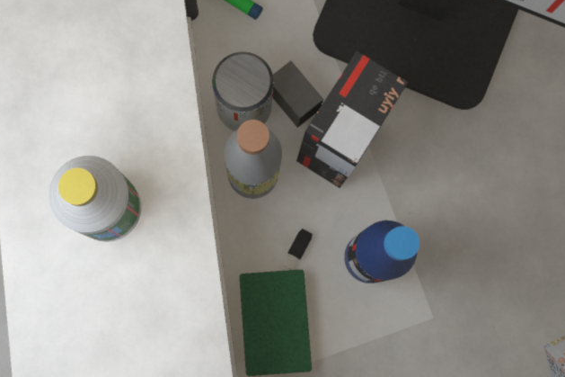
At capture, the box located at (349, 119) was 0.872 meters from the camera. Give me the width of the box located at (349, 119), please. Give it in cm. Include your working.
Depth ≈ 87.2 cm (as stated)
Opposite edges: (323, 103), (374, 135)
Apparent size = √((374 - 323)² + (135 - 103)²) = 60 px
Focal length ≈ 880 px
True size = depth × apparent size / focal length = 87.2 × 60 / 880 = 5.9 cm
